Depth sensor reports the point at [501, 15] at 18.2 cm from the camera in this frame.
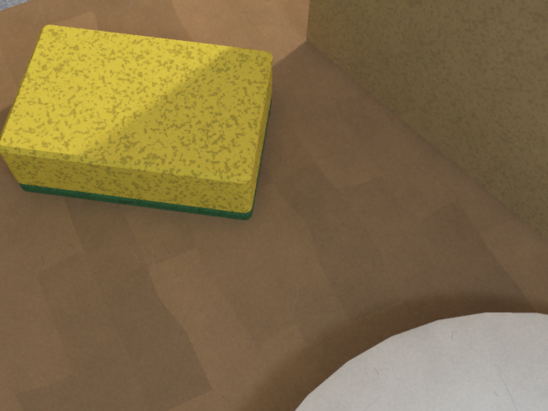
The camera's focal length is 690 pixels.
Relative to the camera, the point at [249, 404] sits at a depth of 20.1 cm.
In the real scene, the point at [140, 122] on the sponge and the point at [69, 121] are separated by 2.2 cm, point to point.
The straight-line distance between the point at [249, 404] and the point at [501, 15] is 12.8 cm.
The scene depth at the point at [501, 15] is 18.2 cm.
